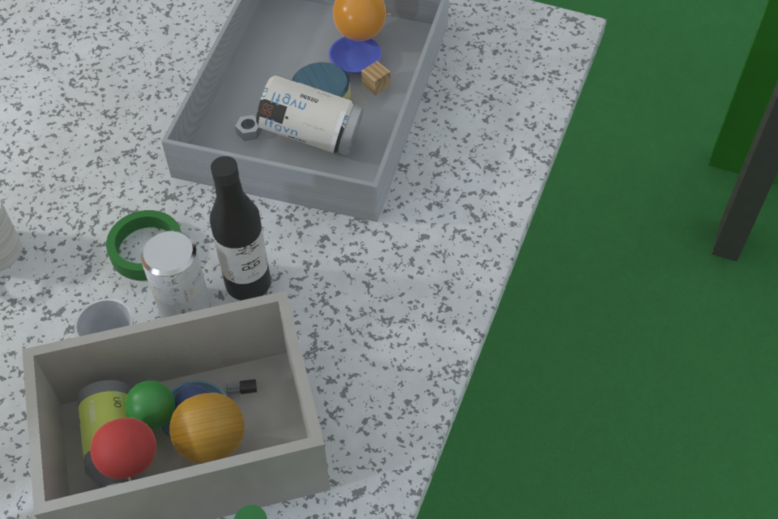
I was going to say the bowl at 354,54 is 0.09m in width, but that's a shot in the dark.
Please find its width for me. 0.08m
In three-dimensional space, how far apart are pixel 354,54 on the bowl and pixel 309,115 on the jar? 0.21m
